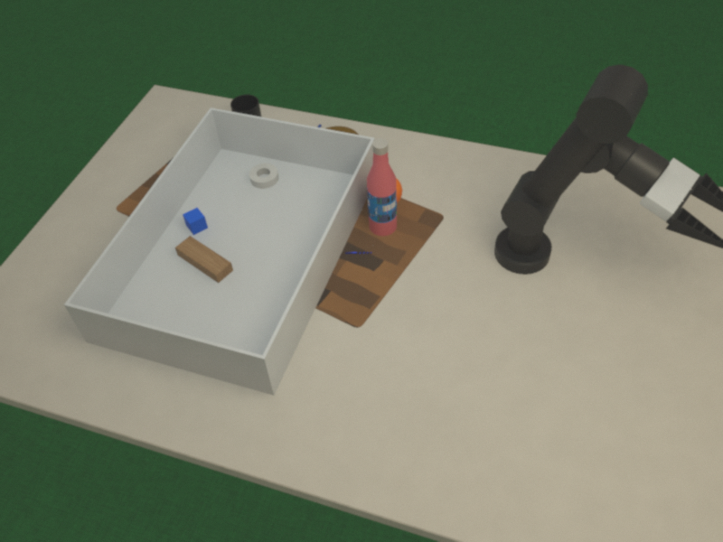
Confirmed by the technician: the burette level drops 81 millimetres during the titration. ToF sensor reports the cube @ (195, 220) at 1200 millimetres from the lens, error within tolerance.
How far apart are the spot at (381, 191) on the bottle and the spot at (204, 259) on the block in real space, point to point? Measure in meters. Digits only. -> 0.3
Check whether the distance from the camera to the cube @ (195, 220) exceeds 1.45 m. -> no
